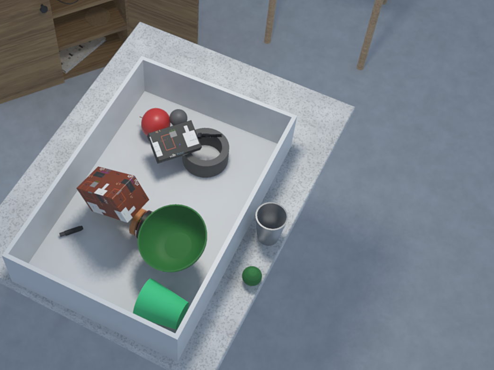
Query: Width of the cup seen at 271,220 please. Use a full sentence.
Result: Measured across, the cup seen at 271,220 comes to 0.07 m.
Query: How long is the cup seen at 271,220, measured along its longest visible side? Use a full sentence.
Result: The span of the cup seen at 271,220 along its longest direction is 0.09 m.
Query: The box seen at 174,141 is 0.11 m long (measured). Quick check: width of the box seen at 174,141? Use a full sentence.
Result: Width-wise, the box seen at 174,141 comes in at 0.07 m.
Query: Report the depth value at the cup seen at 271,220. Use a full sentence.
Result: The cup seen at 271,220 is at a depth of 1.78 m.
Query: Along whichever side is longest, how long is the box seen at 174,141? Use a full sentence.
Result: The true length of the box seen at 174,141, not its pixel size, is 0.11 m.
